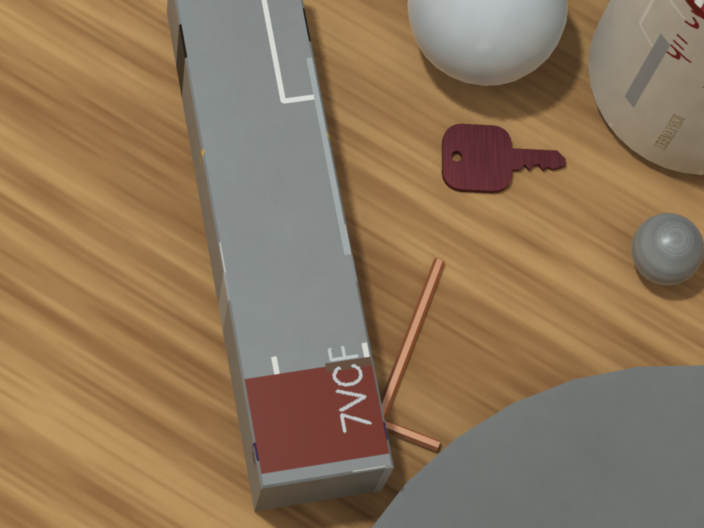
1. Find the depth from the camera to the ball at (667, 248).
The camera is 785 millimetres from the ball at (667, 248).
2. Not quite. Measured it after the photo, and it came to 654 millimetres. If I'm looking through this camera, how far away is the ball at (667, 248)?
654 millimetres.
